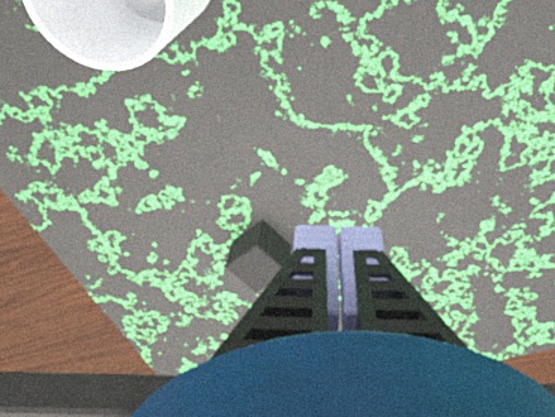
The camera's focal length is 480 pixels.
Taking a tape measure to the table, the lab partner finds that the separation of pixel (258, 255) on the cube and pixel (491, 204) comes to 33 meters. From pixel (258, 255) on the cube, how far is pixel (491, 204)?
That 33 meters doesn't fit this picture. I'd estimate 0.21 meters.
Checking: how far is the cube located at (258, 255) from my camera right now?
approx. 0.421 meters
